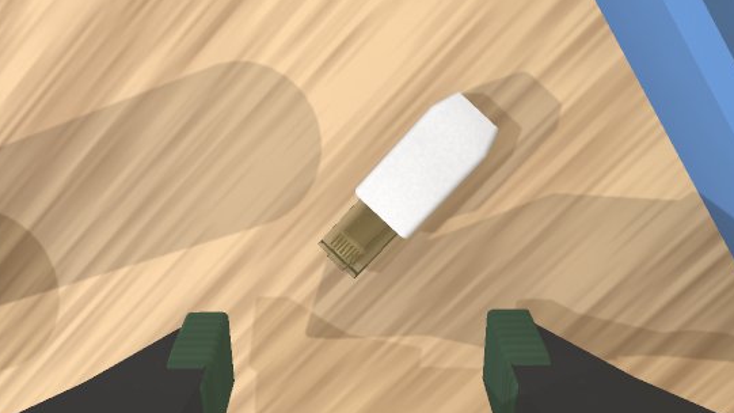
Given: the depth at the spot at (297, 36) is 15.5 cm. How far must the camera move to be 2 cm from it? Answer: 13.5 cm.
